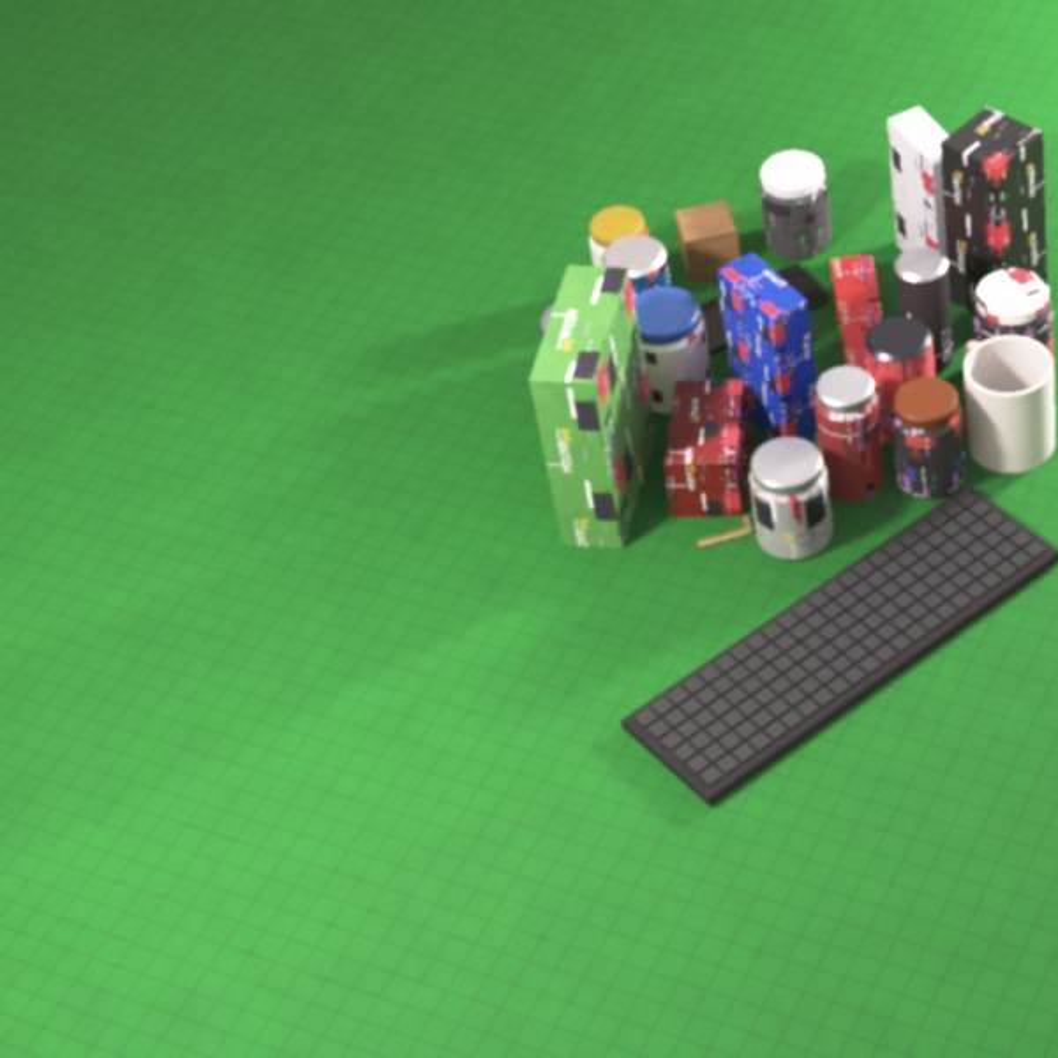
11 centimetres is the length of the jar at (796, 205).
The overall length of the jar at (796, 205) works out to 11 centimetres.
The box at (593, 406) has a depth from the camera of 255 centimetres.
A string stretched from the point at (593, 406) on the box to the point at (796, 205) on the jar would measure 45 centimetres.
